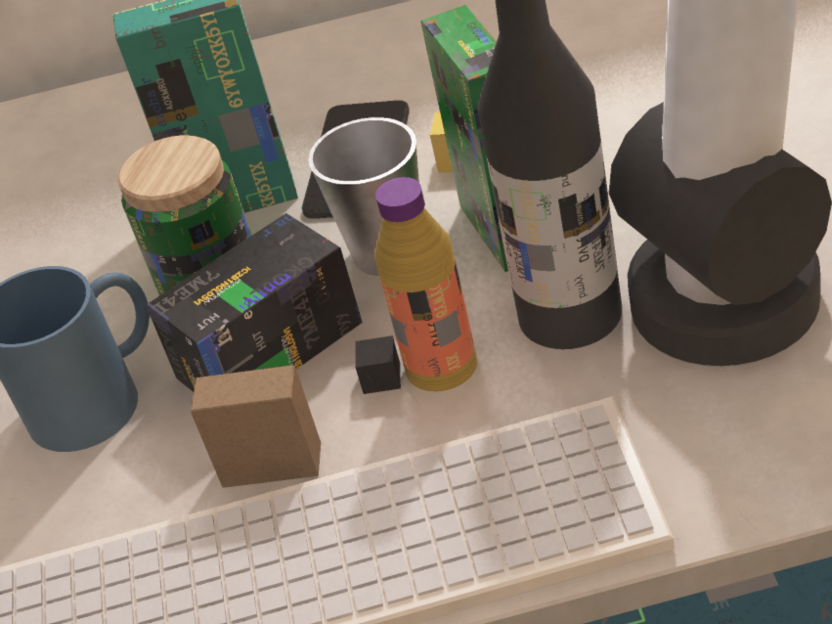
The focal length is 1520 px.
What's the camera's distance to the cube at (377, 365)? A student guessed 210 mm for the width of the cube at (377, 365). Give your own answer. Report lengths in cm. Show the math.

True size ≈ 3.1 cm
Endpoints: (355, 368), (398, 361)
Size in the image = √((398 - 355)² + (368 - 361)²) = 44 px
Distance = focal length · true size / size in the image = 1520 · 3.1 / 44 = 107.1 cm
